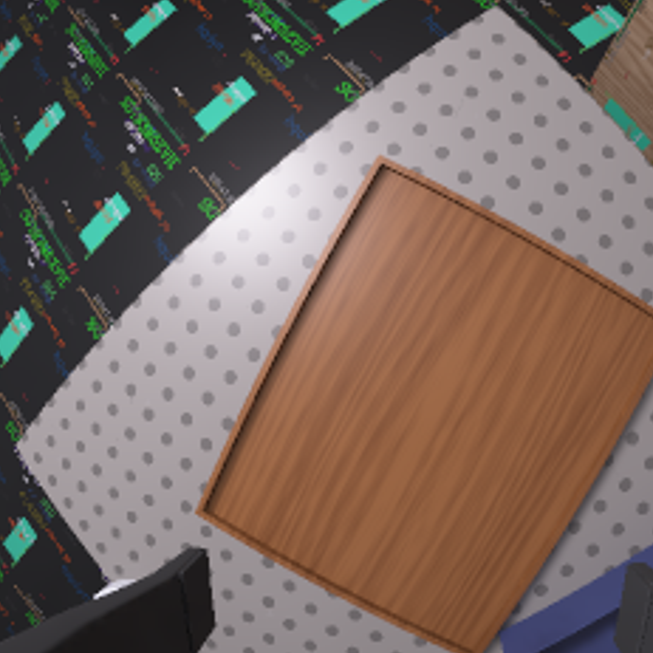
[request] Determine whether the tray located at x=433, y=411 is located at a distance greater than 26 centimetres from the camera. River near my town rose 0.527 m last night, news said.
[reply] yes
